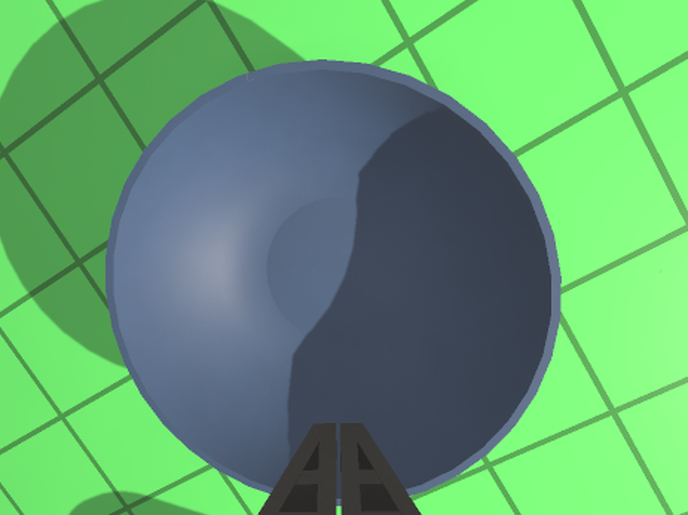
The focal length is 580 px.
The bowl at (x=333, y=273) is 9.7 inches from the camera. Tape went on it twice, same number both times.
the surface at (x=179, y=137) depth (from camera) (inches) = 7.8
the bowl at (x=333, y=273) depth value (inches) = 9.7
